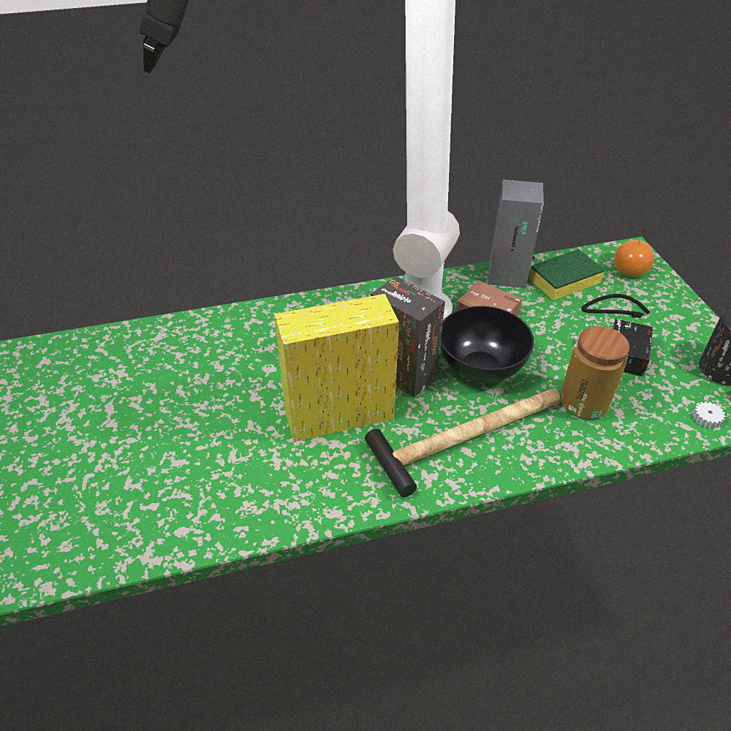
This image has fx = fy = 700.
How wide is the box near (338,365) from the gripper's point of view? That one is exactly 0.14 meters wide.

0.14 meters wide.

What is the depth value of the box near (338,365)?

The depth is 0.835 meters.

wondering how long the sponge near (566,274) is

It's 0.105 meters long.

